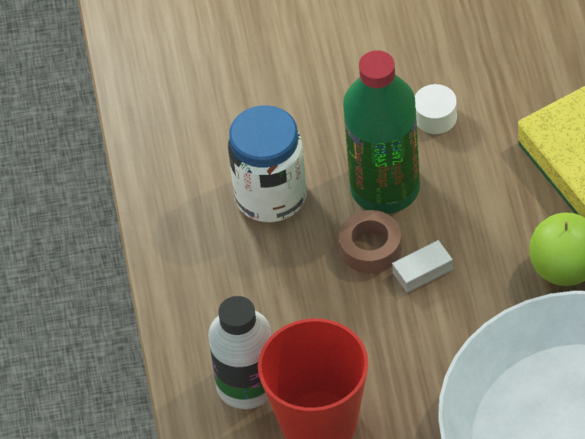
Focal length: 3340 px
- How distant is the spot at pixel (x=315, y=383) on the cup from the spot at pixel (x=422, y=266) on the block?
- It's about 0.15 m.
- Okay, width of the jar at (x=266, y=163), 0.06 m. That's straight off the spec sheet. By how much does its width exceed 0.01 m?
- That would be 0.05 m.
